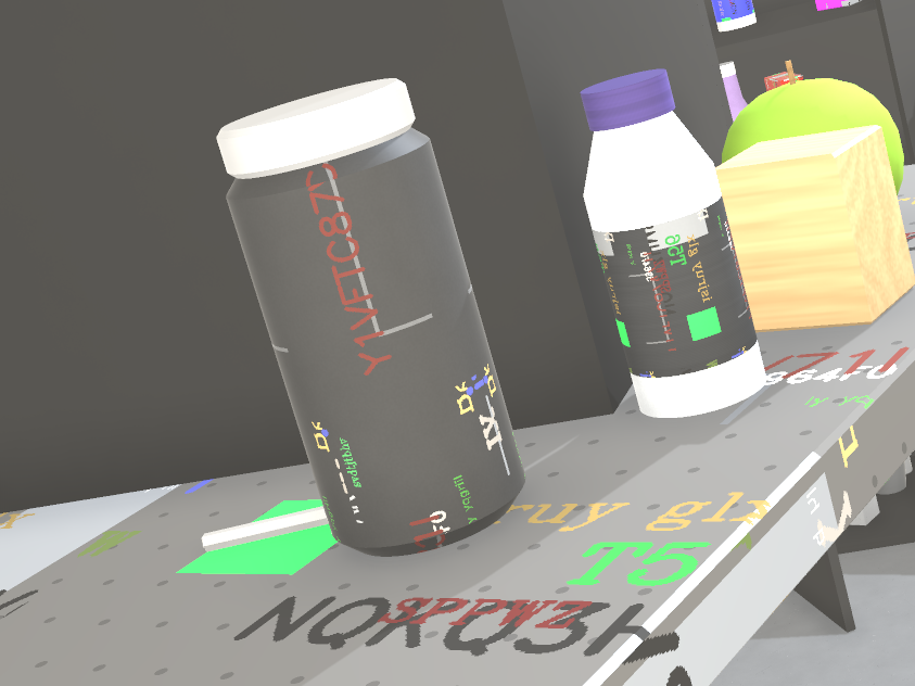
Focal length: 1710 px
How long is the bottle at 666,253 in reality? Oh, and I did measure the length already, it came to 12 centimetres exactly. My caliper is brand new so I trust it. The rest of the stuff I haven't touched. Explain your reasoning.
True span ≈ 12.0 cm, as given
Answer: 12.0 cm
